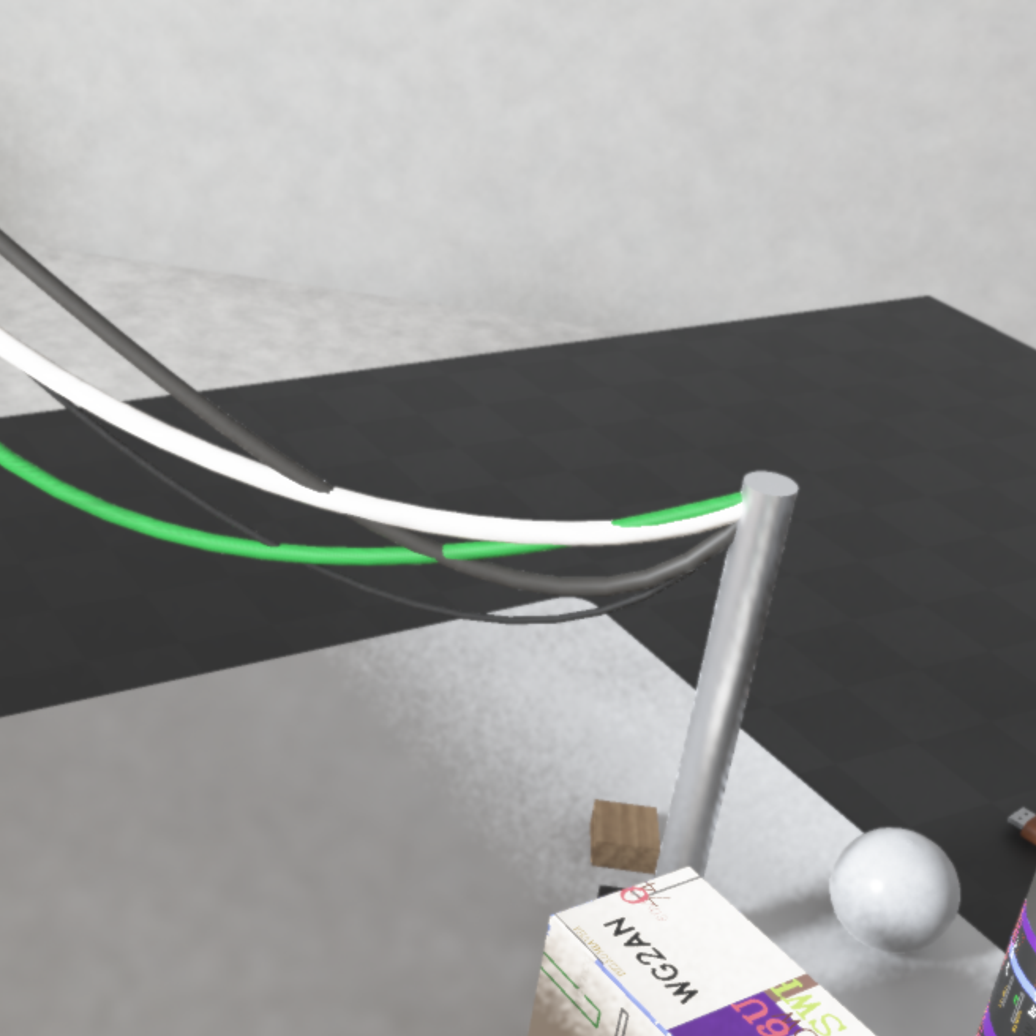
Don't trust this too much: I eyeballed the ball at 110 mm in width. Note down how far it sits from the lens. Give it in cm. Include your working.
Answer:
Physical span ≈ 5.5 cm
Edges: (831, 890), (959, 890)
Span in pixels = 959 − 831 = 128 px
Focal length ≈ 1750 px
Depth = focal length × physical span / span in pixels = 1750 × 5.5 / 128 = 75.2 cm
